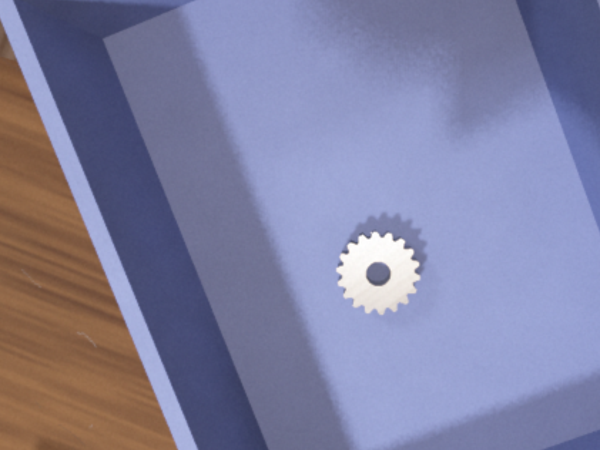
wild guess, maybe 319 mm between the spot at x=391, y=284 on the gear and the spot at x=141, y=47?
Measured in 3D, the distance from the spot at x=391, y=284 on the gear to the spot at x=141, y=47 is 110 mm.
